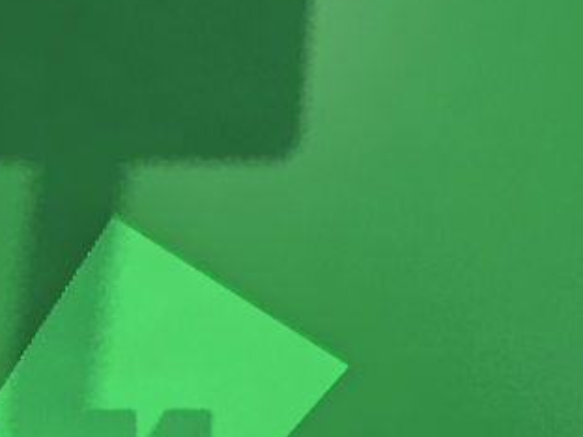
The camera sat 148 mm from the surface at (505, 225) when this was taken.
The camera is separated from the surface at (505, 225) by 148 mm.
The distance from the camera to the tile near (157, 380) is 142 mm.
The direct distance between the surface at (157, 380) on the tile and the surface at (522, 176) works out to 93 mm.
